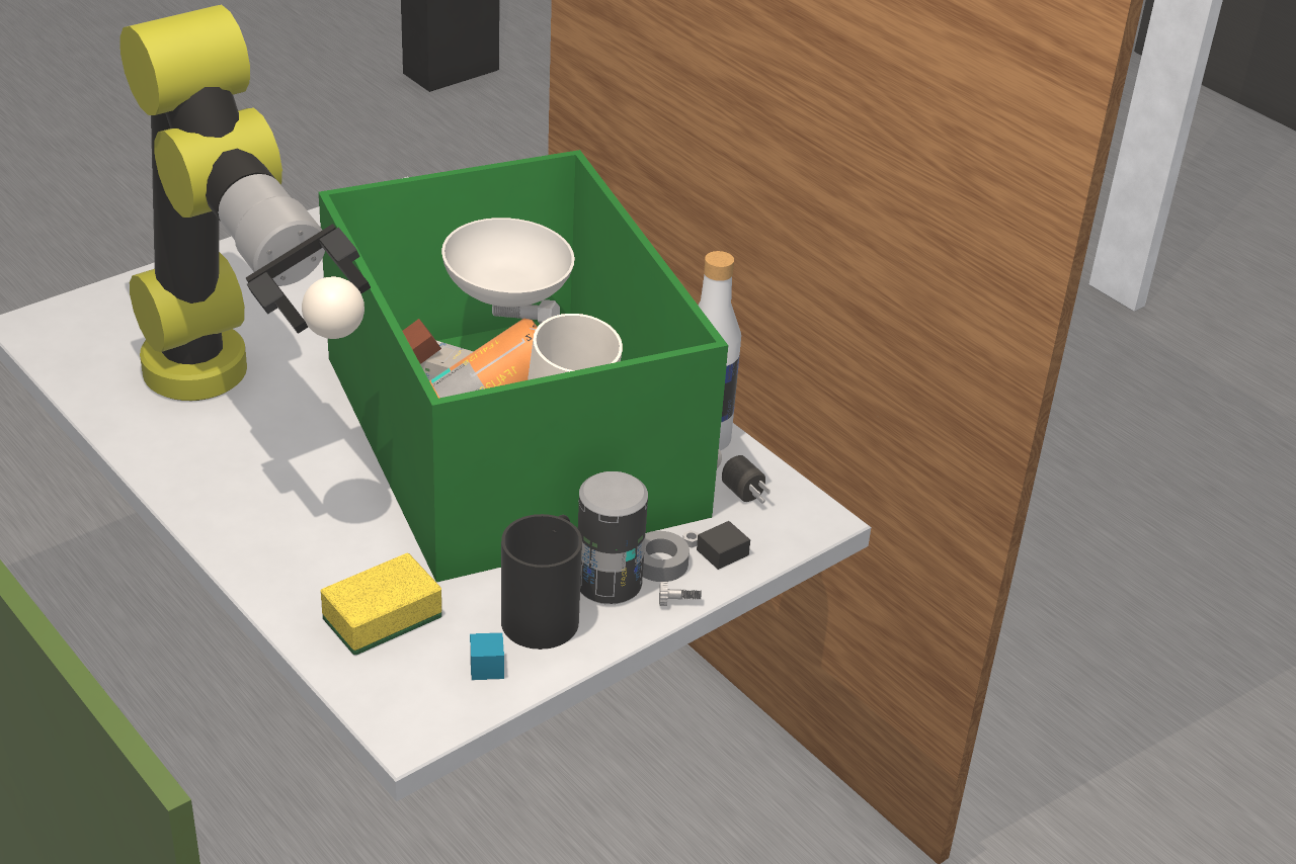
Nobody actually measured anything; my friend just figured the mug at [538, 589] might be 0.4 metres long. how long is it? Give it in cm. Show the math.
Depth ≈ 181.7 cm
Edge pixels: (541, 514), (541, 649)
Size in pixels = 649 - 514 = 135 px
Focal length ≈ 1910 px
True size = depth × size in pixels / focal length = 181.7 × 135 / 1910 = 12.8 cm
